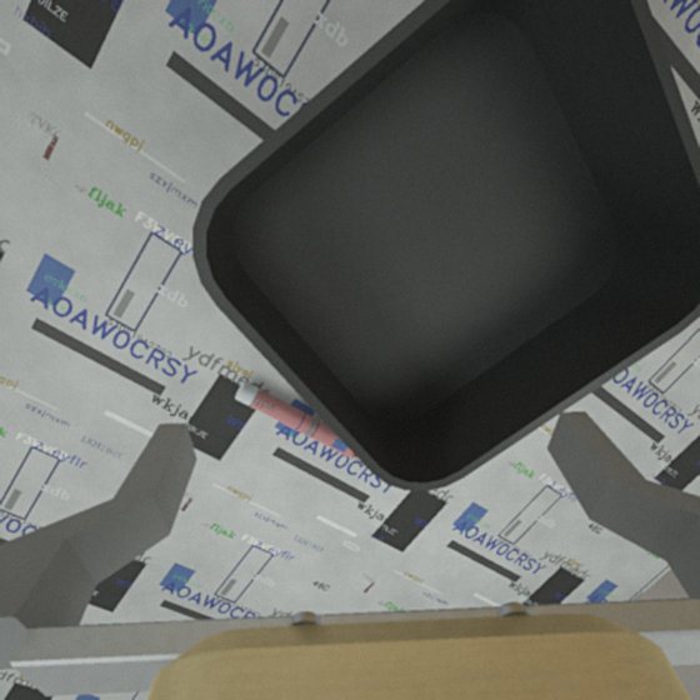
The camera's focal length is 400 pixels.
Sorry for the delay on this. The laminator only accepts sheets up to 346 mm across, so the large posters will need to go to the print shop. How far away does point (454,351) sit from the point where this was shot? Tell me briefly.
Depth: 250 mm.
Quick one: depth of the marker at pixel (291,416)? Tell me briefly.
I'd say 245 mm.
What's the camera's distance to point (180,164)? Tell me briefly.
203 mm, roughly.
